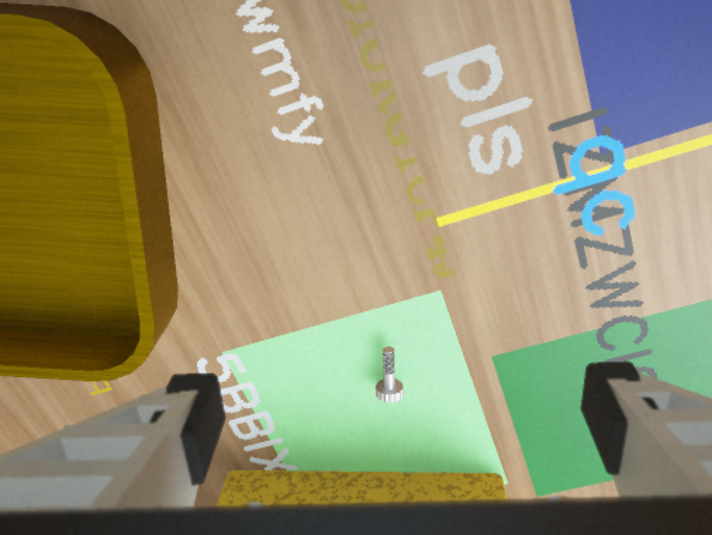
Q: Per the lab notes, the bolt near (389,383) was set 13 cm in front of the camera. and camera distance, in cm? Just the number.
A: 13
